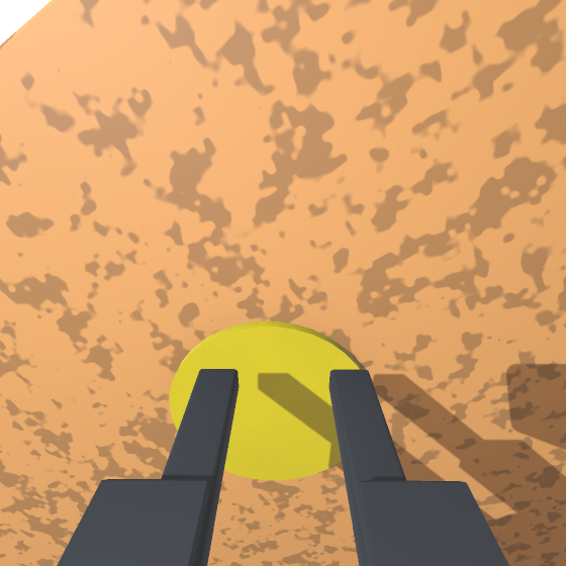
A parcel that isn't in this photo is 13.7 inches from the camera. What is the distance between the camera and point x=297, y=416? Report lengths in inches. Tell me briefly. Somewhere near 5.7 inches.
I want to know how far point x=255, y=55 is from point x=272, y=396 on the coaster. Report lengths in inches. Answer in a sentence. I get 4.9 inches.
